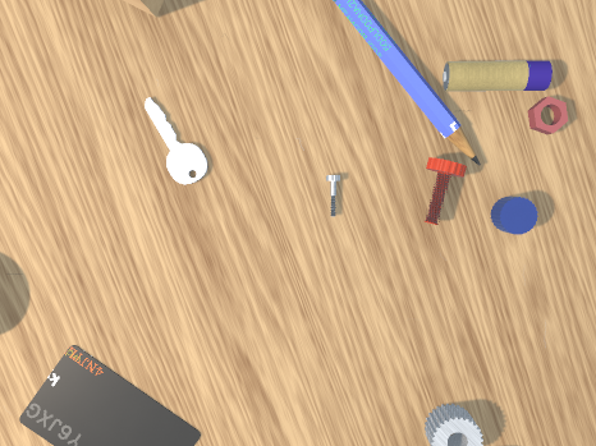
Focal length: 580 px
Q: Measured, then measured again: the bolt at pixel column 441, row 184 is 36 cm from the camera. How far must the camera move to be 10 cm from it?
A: 26 cm.
